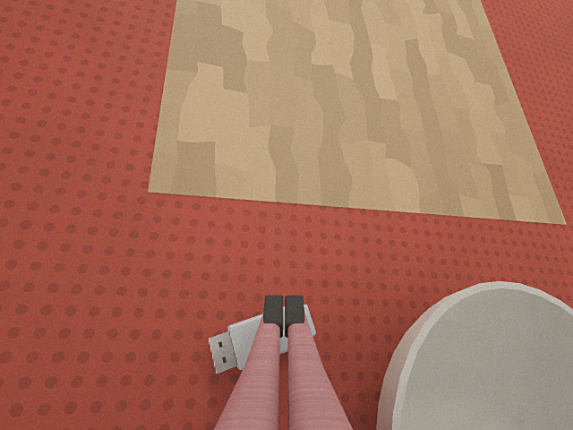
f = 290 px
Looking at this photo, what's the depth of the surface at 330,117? 191 mm.
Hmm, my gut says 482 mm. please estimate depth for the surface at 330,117 191 mm.
